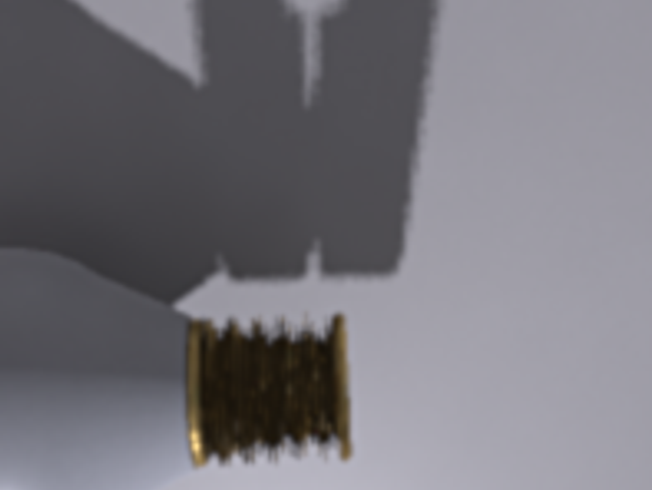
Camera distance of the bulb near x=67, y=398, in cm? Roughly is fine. 12 centimeters
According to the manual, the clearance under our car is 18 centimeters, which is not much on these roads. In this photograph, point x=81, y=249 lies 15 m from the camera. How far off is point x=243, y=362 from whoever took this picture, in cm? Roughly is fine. 13 centimeters
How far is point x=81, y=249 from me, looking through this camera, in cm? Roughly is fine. I think there's been a mix-up: it looks like 15 centimeters, not 15 m.
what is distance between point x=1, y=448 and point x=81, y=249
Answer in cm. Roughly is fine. 3 centimeters
